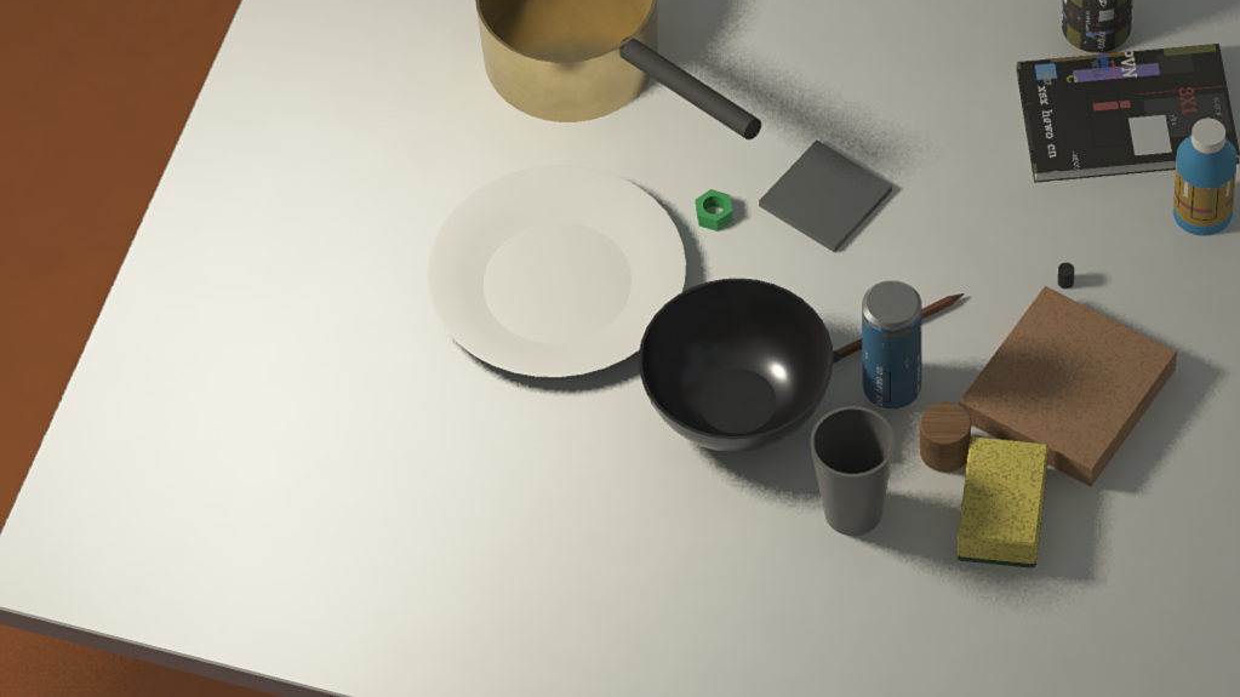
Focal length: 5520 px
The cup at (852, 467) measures 0.06 m across.
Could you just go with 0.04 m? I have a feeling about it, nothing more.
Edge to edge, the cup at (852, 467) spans 0.06 m.
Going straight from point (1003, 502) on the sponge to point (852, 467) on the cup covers 0.14 m.
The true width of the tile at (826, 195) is 0.09 m.
